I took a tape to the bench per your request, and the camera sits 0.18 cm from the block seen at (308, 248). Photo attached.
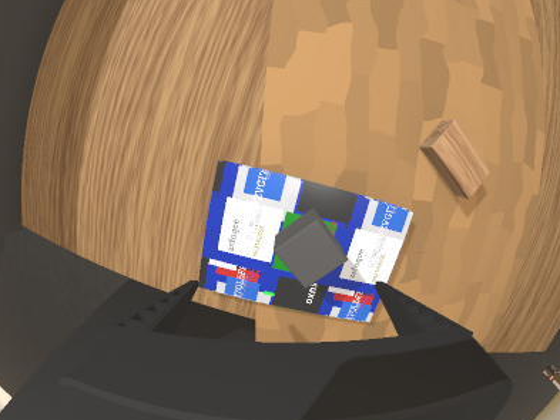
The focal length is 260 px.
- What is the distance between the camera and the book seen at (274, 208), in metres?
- 0.22 m.
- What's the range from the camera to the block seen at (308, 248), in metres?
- I think there's been a mix-up: it looks like 0.18 m, not 0.18 cm.
